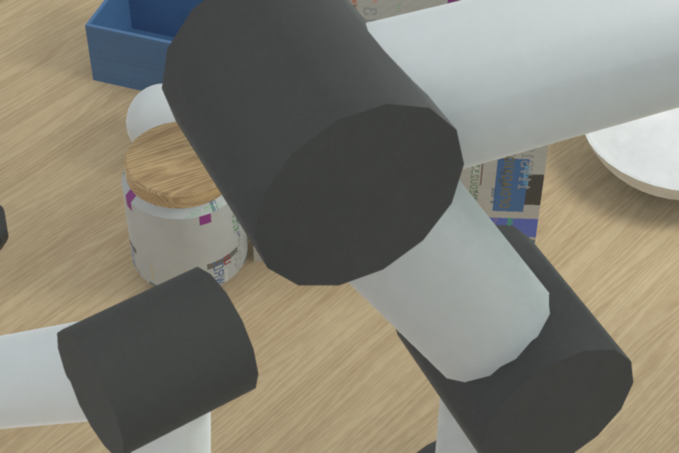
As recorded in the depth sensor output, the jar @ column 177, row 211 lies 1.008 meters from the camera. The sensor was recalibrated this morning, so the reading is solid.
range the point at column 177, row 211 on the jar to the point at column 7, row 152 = 0.239 meters
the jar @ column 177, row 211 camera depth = 1.008 meters
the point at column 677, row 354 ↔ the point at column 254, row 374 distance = 0.557 meters
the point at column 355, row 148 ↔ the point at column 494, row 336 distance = 0.189 meters
